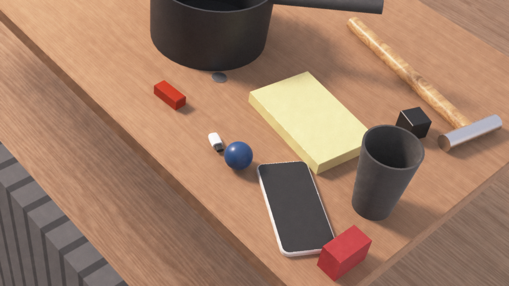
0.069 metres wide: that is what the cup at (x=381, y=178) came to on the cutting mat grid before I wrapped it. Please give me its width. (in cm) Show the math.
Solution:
Physical size ~ 6.9 cm (given)
There's nothing to calculate: the width is 6.9 cm.
